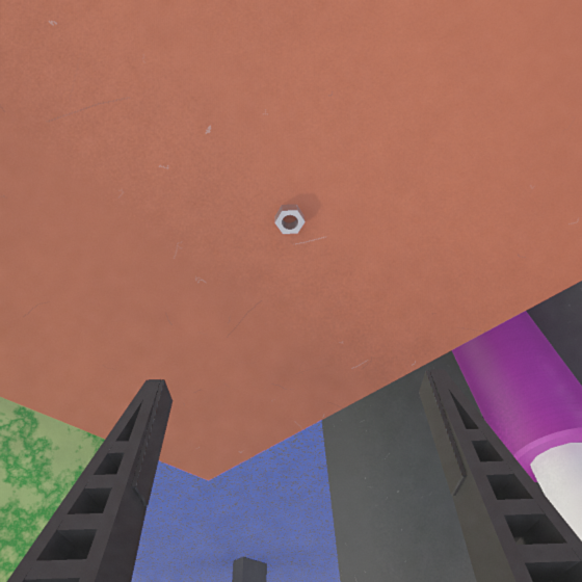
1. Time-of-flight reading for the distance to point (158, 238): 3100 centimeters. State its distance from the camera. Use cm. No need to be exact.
I think there's been a mix-up: it looks like 21 centimeters, not 3100 centimeters.
